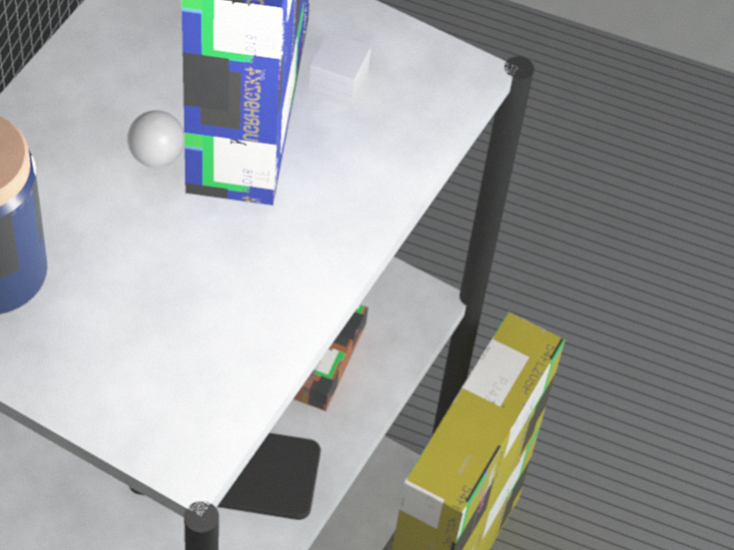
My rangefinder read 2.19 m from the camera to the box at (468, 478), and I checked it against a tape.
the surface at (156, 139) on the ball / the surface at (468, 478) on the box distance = 0.61 m
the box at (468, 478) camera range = 2.19 m
